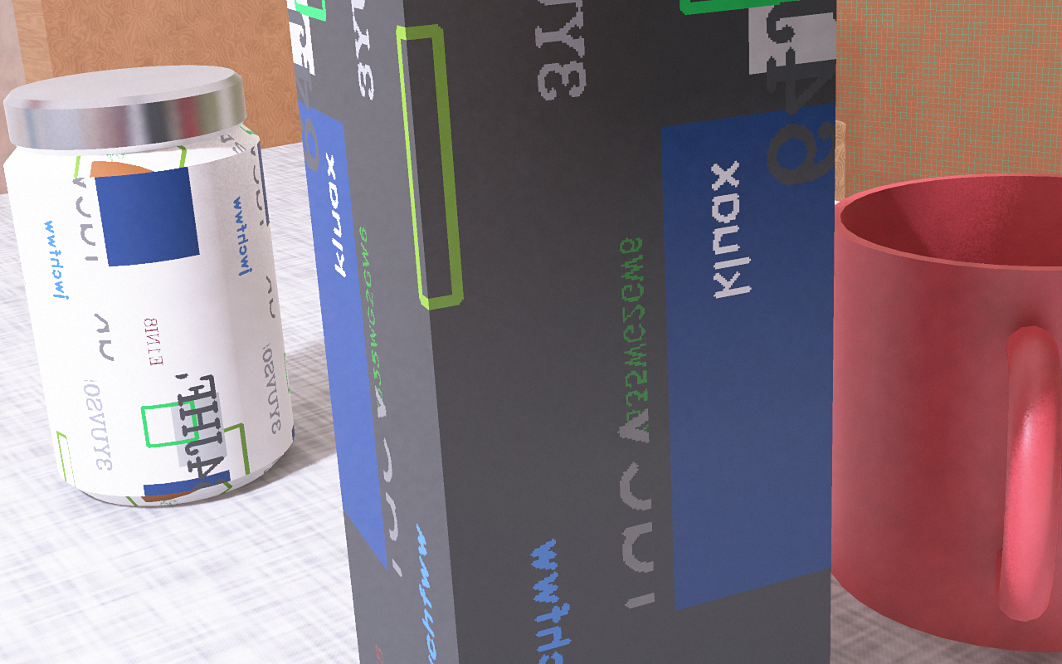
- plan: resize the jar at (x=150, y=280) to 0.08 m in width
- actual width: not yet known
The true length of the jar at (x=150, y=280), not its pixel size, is 0.129 m.
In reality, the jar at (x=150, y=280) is 0.07 m wide.
